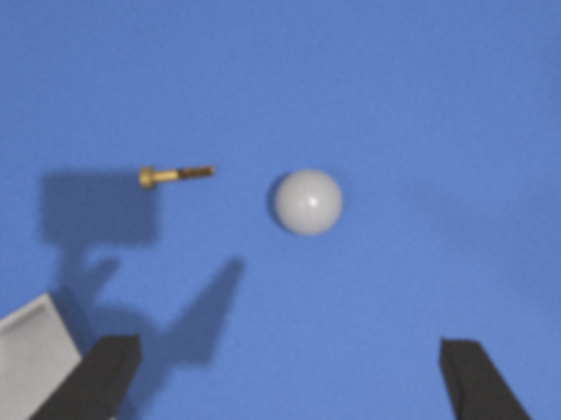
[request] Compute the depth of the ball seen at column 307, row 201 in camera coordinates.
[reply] 33.7 centimeters
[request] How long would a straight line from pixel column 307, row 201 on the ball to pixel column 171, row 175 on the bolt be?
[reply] 9.5 centimeters
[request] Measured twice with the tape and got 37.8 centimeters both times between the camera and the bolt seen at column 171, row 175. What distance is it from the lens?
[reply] 37.8 centimeters
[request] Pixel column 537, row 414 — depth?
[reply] 33.5 centimeters
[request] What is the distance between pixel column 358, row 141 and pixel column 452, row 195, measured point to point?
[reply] 6.8 centimeters
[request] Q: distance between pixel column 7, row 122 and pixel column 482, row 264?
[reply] 32.3 centimeters
